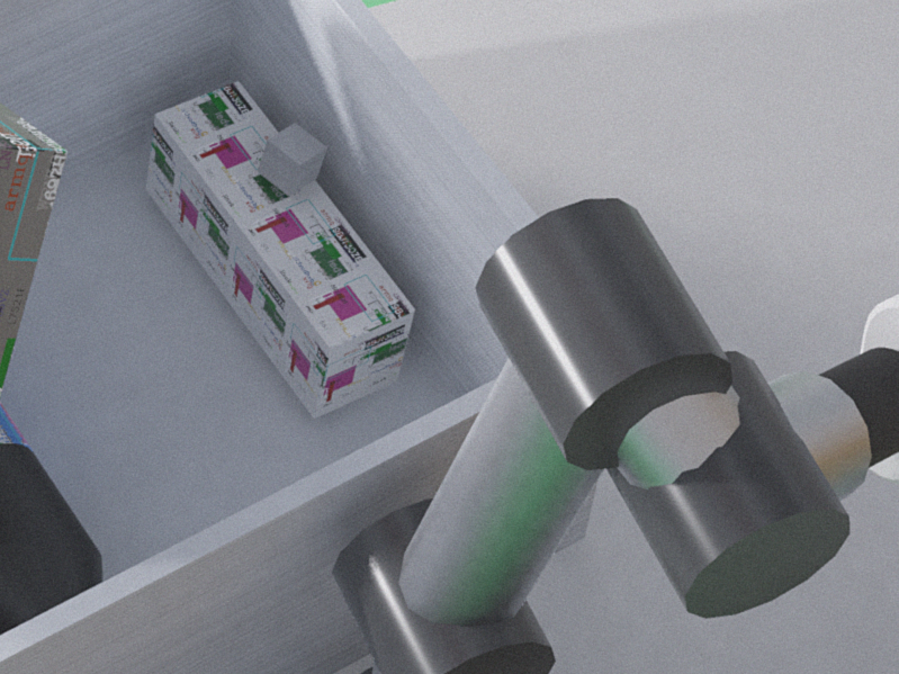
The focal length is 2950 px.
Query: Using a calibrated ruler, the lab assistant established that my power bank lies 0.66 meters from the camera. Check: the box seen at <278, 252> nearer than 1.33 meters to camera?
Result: no
